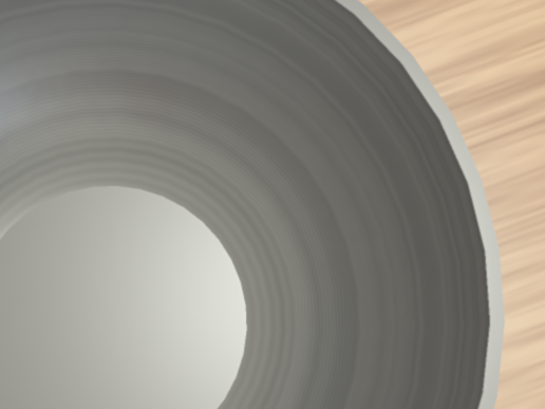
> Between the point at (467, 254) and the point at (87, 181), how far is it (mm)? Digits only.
106
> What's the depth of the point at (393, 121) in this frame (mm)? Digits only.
306
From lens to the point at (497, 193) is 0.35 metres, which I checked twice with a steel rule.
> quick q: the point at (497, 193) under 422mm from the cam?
Yes
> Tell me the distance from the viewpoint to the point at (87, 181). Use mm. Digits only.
342
